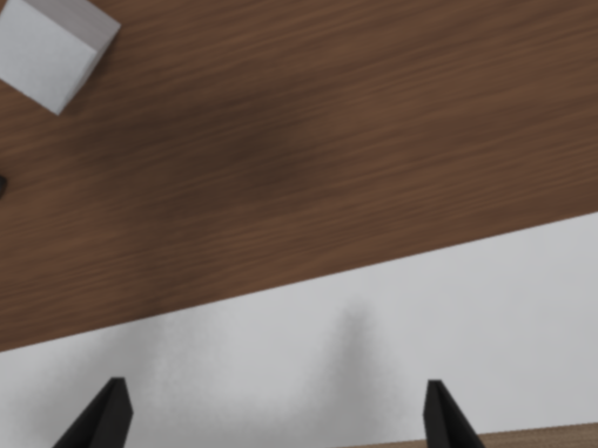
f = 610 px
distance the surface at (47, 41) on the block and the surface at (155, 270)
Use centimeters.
9.9
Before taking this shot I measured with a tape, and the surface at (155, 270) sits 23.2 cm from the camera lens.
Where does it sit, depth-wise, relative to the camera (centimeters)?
23.2
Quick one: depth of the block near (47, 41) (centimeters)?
15.7
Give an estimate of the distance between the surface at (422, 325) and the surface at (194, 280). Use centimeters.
9.2
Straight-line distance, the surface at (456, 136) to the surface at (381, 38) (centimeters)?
4.1
